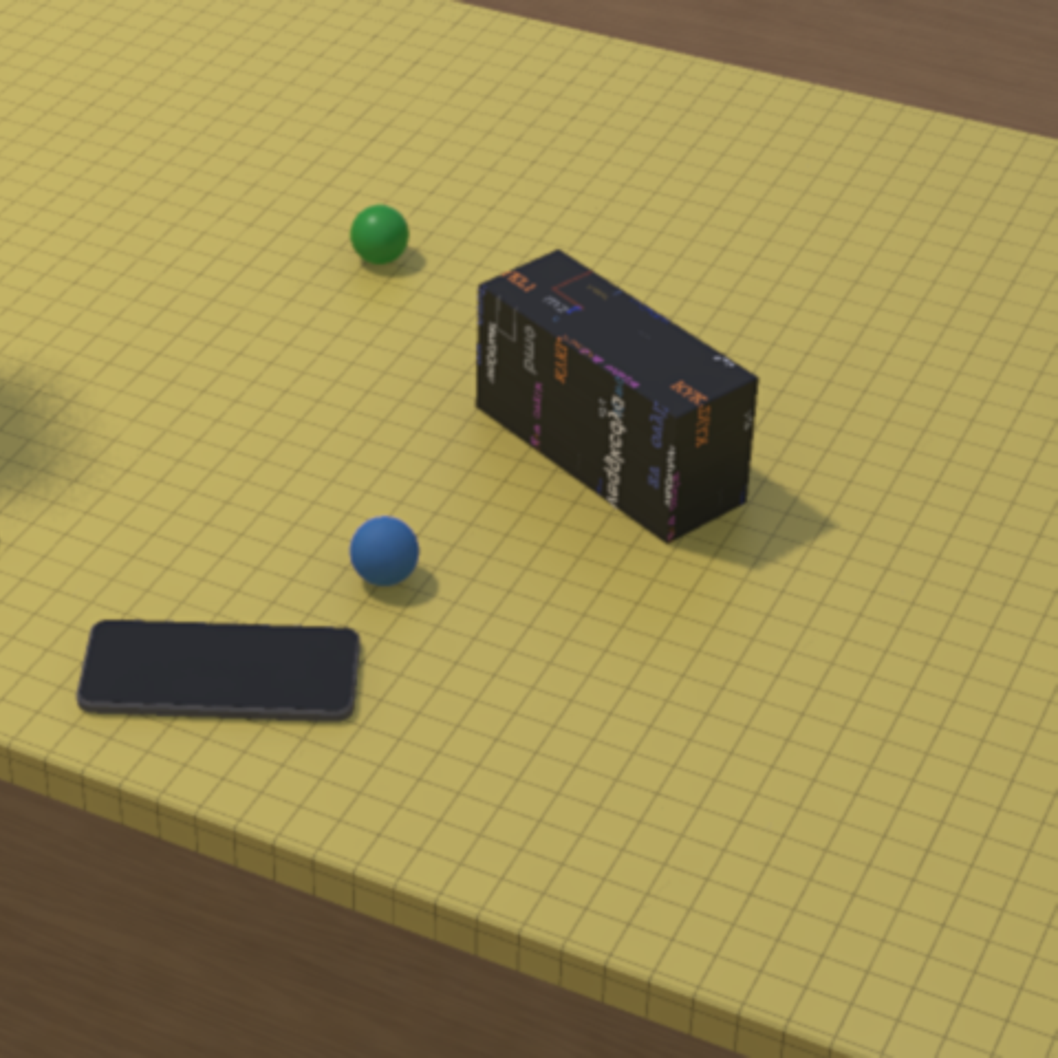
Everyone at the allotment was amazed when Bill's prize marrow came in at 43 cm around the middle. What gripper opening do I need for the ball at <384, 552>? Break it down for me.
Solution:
Distance from the camera ~ 153.6 cm
Edges: (351, 551), (417, 551)
Apparent size = 417 - 351 = 66 px
Focal length ~ 2730 px
Real size = distance from the camera * apparent size / focal length = 153.6 * 66 / 2730 = 3.7 cm
